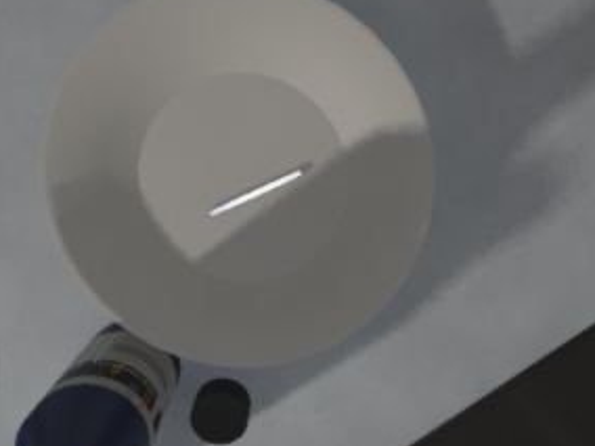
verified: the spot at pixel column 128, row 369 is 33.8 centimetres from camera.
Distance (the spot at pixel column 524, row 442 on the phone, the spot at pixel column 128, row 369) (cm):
25.4
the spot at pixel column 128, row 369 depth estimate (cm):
33.8
